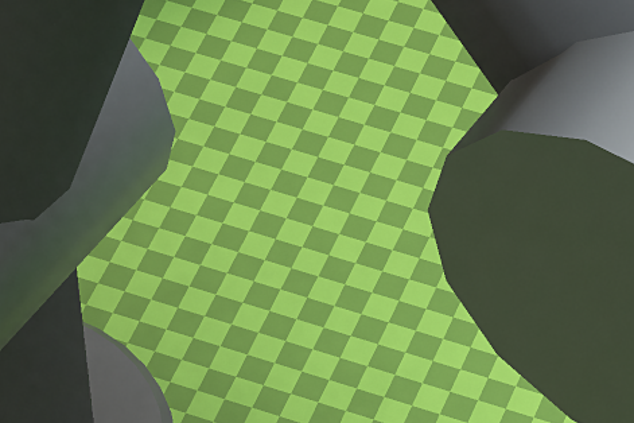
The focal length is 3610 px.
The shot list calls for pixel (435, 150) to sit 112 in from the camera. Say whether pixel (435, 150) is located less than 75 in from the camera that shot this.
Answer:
yes
